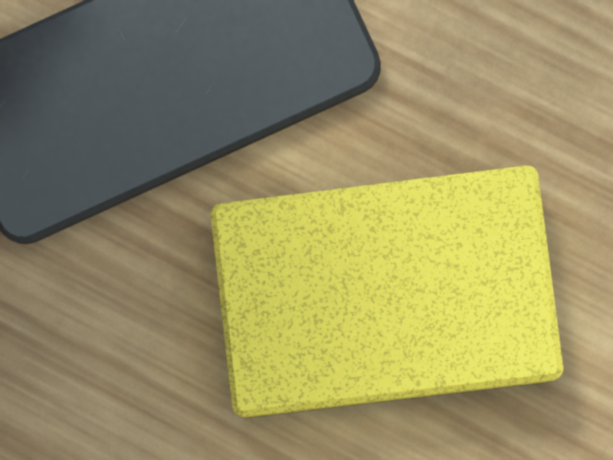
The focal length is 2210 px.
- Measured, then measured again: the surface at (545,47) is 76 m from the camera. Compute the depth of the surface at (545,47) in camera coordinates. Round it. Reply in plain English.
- About 76 centimetres, going by the photo. Is 76 m a typo?
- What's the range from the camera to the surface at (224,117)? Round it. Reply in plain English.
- Estimated at 76 centimetres.
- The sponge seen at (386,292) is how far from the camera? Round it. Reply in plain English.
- About 73 centimetres.
